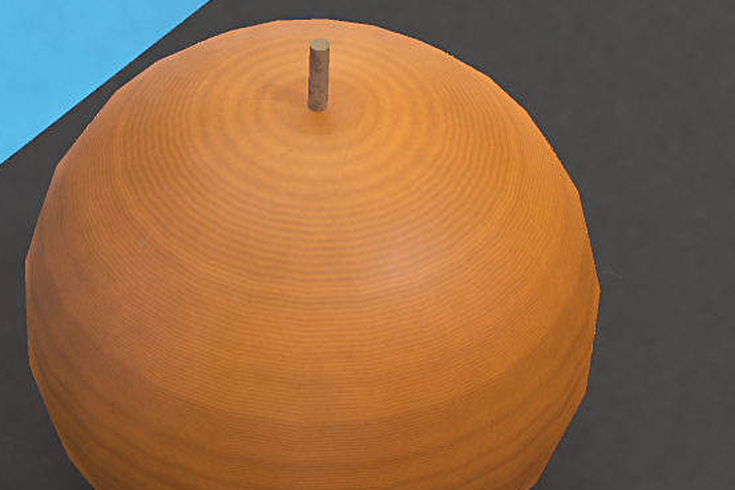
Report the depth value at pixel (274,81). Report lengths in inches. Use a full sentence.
The distance from the camera to pixel (274,81) is 15.2 inches.
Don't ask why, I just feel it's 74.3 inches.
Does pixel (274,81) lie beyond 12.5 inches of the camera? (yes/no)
Yes
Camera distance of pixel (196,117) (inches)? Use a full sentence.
Measured from the camera, pixel (196,117) is 15.1 inches away.
